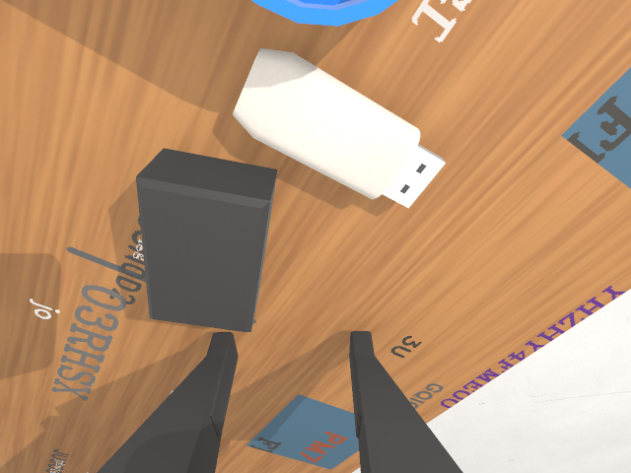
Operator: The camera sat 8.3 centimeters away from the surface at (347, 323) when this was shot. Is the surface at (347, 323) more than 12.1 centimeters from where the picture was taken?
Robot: No
